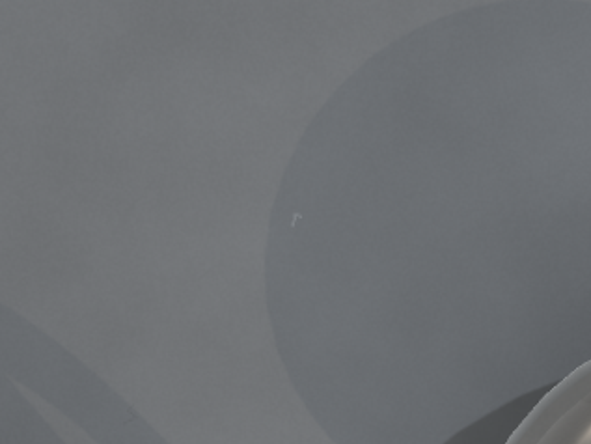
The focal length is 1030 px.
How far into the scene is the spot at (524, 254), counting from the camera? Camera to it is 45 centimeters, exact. 45 centimeters
